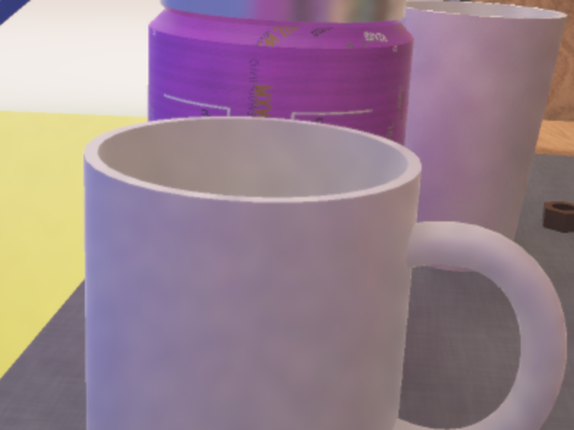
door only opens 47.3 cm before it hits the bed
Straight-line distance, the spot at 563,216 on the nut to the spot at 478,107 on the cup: 11.3 cm.
